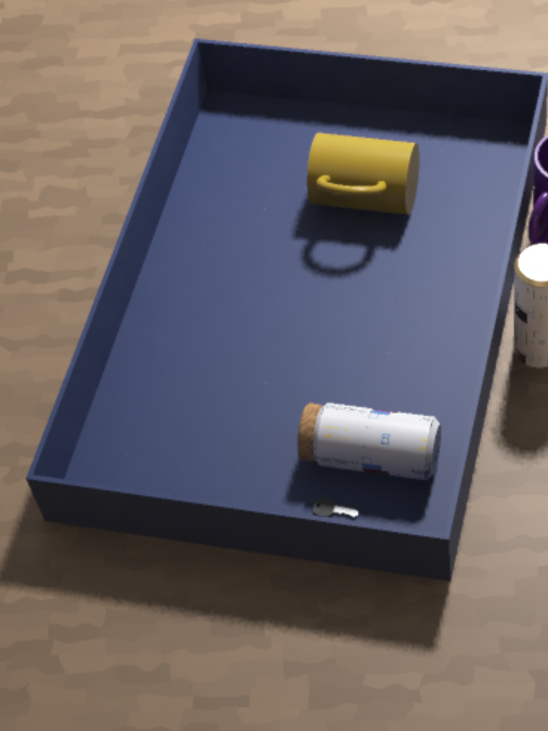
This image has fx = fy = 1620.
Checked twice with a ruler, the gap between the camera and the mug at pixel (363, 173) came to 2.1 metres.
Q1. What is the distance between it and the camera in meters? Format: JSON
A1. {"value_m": 2.1}

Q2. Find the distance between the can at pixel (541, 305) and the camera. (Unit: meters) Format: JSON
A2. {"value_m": 1.88}

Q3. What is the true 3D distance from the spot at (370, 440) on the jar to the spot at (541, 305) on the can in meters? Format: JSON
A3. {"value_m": 0.26}

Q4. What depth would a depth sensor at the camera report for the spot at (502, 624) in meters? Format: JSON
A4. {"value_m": 1.78}

